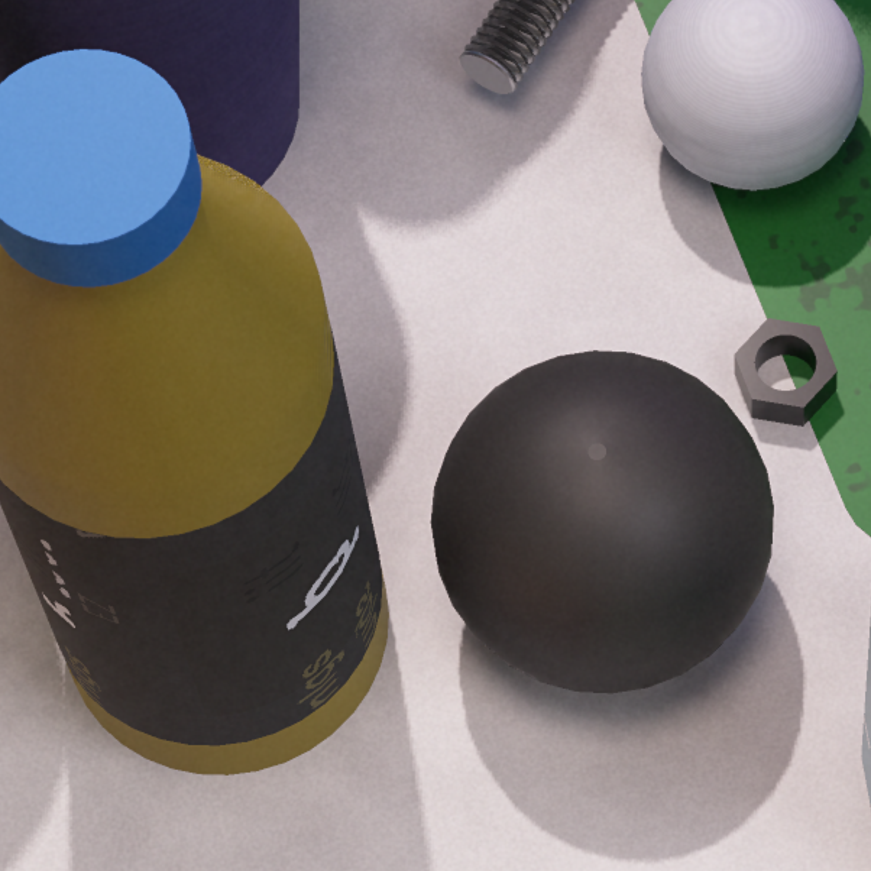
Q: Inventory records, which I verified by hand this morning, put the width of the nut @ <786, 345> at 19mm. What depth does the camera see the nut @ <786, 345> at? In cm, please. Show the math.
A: Real span = 1.9 cm (as stated)
Endpoints: (734, 364), (837, 380)
Apparent span = √((837 - 734)² + (380 - 364)²) = 104 px
Focal length ≈ 4270 px
Depth = focal length · real span / apparent span = 4270 · 1.9 / 104 = 78.0 cm
